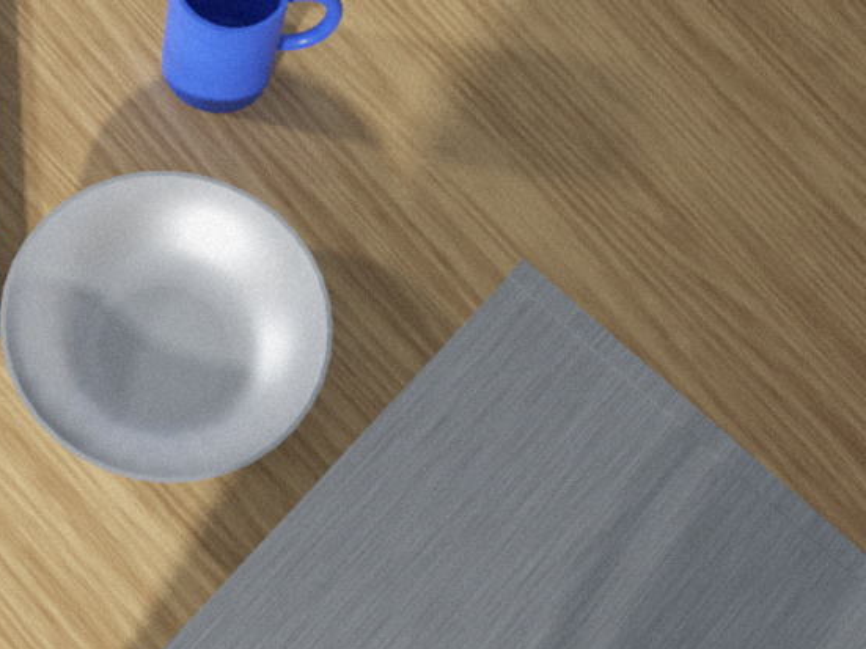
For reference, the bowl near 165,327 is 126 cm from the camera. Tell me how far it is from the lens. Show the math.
Distance = 126.0 cm (from the question)
So the depth is 126.0 cm.
